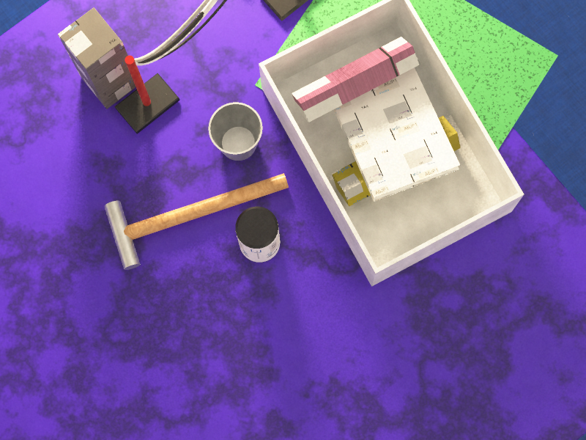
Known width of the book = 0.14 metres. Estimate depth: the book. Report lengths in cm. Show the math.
Actual size ≈ 14.0 cm, as given
Edges: (354, 156), (437, 118)
Size in pixels = √((437 - 354)² + (156 - 118)²) = 91 px
Focal length ≈ 1250 px
Depth = focal length · actual size / size in pixels = 1250 · 14.0 / 91 = 192.3 cm
